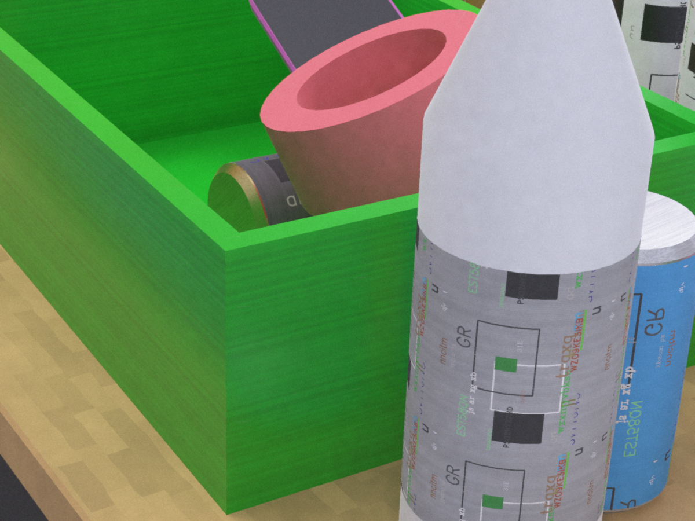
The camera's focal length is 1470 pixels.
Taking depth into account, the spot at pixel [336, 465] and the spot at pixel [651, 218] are 16.6 cm apart.
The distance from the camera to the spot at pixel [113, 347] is 67.6 cm.
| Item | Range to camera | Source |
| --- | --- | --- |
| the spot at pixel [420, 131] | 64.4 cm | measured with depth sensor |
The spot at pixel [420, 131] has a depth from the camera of 64.4 cm.
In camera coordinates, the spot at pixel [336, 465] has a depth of 61.7 cm.
